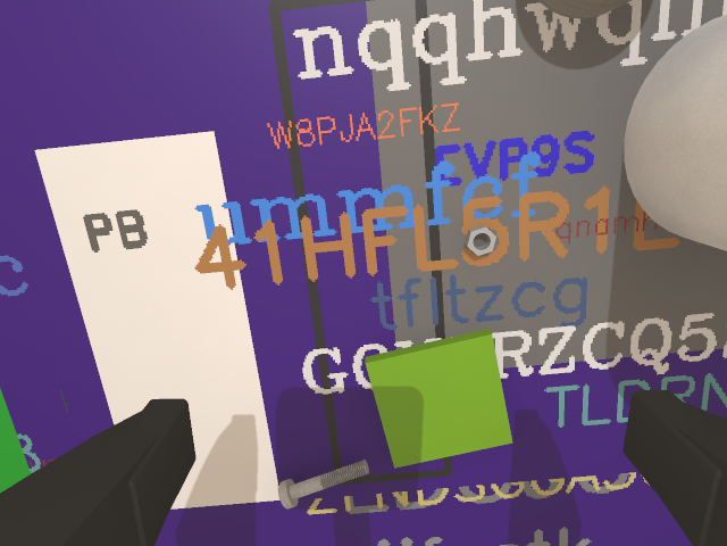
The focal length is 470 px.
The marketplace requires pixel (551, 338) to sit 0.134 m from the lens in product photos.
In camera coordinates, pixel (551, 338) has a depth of 0.187 m.
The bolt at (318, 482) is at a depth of 0.197 m.
